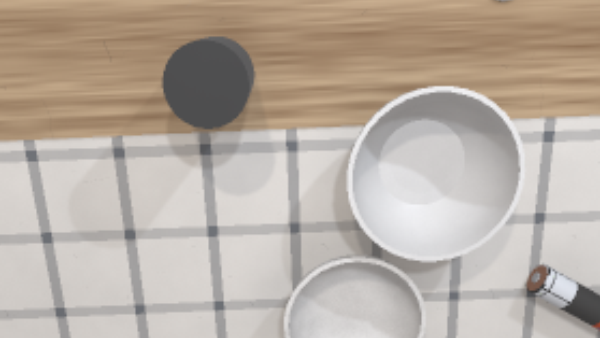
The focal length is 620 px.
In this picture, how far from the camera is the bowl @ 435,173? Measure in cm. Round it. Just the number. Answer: 39
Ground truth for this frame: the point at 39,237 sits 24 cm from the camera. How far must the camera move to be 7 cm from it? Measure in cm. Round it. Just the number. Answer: 17
